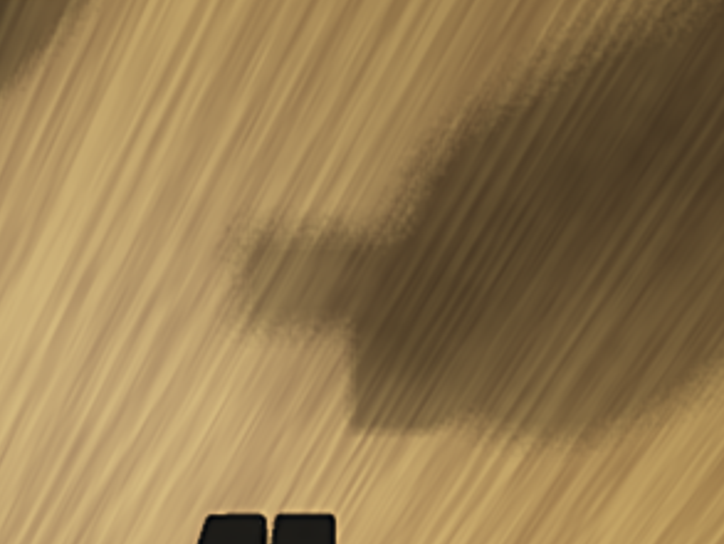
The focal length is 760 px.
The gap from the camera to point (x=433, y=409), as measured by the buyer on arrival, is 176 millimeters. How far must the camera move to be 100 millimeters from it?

76 millimeters

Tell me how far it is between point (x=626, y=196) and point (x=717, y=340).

41 millimeters

